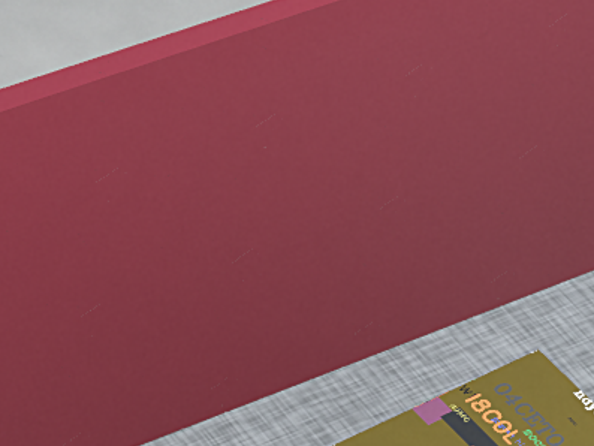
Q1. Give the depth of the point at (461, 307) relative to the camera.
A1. 3.07m

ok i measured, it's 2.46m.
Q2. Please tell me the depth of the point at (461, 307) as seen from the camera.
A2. 2.46m

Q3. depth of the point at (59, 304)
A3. 2.22m

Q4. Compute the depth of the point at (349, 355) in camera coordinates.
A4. 2.42m

